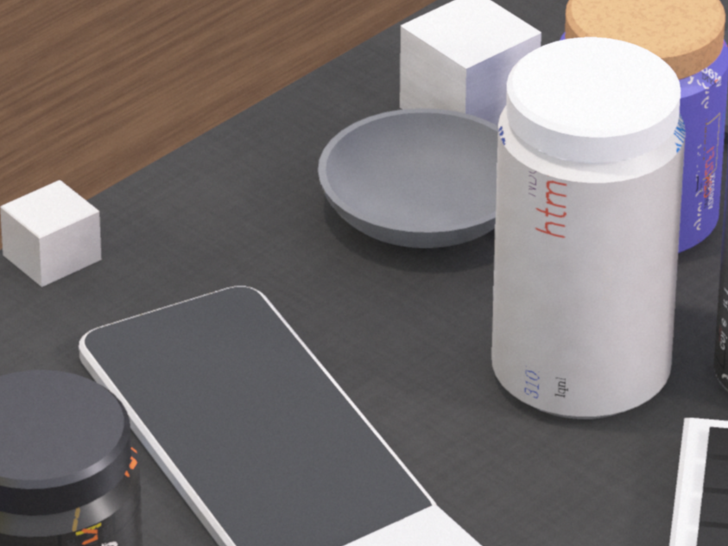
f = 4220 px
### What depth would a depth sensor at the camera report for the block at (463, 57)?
1.7 meters

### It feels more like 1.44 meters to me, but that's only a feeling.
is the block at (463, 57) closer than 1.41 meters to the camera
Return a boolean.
False

